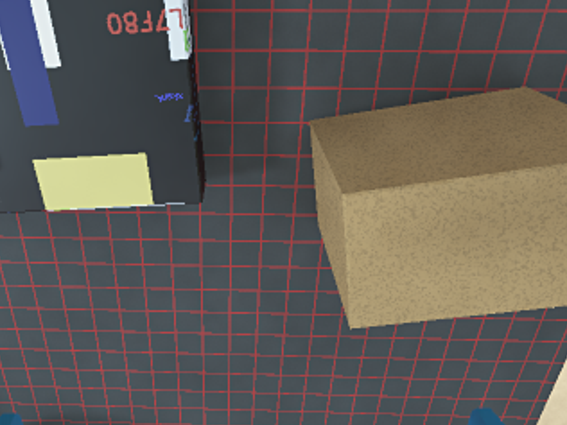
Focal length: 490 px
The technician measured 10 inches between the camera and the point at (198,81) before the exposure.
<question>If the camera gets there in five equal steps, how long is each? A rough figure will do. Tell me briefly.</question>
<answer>That comes to 2 inches.</answer>
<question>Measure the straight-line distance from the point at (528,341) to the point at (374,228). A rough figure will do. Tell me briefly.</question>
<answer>I get 9 inches.</answer>
